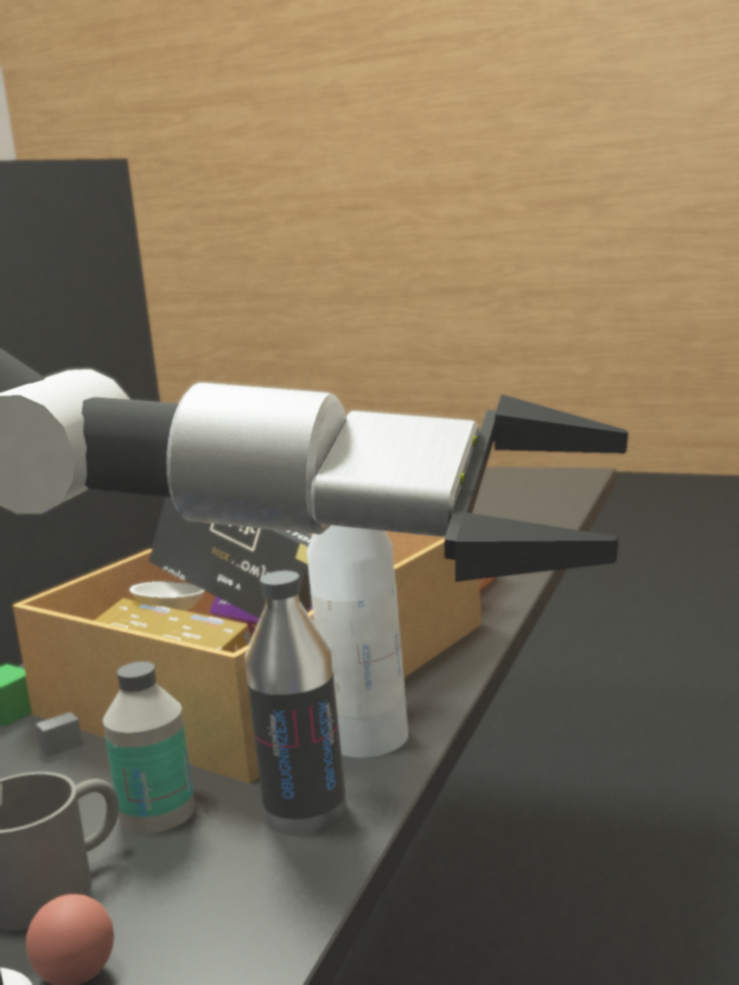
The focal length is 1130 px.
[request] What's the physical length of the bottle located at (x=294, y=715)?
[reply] 0.213 m
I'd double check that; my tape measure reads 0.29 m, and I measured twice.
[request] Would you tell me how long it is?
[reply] 0.29 m
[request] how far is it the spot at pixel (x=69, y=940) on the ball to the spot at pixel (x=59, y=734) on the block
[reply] 0.5 m
